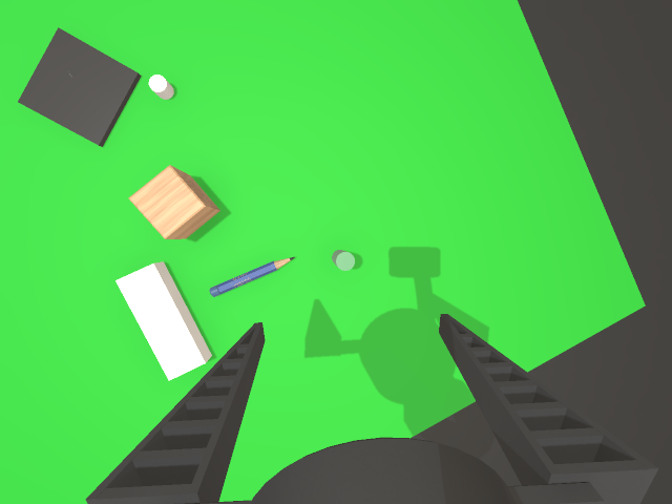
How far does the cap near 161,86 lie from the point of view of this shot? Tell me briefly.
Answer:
Approximately 0.27 metres.
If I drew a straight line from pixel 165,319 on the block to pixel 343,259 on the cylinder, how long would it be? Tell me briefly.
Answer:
roughly 0.176 metres
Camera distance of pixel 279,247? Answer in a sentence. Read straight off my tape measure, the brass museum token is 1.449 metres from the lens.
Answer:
It's 0.301 metres away.
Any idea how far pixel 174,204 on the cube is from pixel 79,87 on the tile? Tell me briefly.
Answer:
Approximately 0.153 metres.
